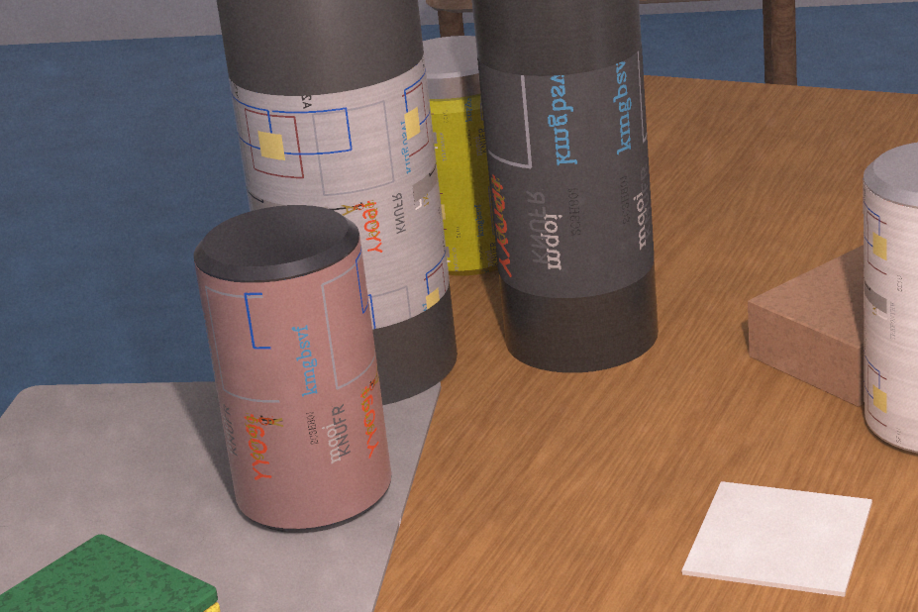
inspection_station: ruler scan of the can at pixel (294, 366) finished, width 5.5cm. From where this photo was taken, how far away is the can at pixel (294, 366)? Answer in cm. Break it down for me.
Real size ~ 5.5 cm (from the question)
Edges: (215, 382), (375, 355)
Size in the image = sqrt((375 - 215)**2 + (382 - 355)**2) = 162 px
Focal length ~ 1720 px
Distance from the camera = focal length * real size / size in the image = 1720 * 5.5 / 162 = 58.4 cm
